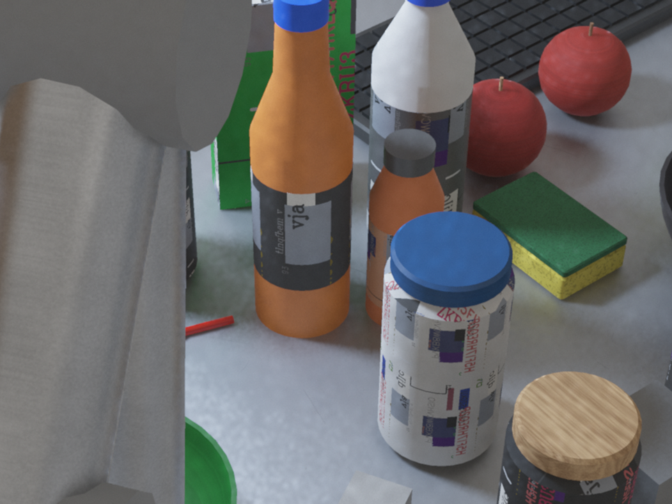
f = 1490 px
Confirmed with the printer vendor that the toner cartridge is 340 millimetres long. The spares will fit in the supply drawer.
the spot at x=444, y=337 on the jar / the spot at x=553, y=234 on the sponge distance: 214 millimetres
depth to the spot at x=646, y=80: 1140 millimetres
